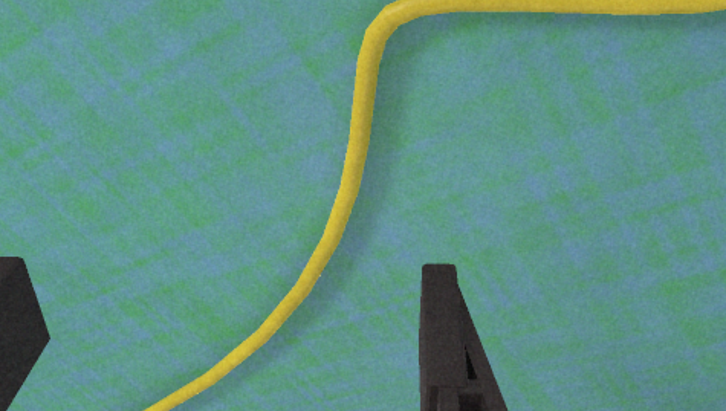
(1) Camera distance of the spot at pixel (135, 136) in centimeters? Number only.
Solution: 19.4
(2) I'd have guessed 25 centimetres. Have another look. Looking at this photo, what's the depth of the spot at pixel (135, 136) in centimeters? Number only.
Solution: 19.4
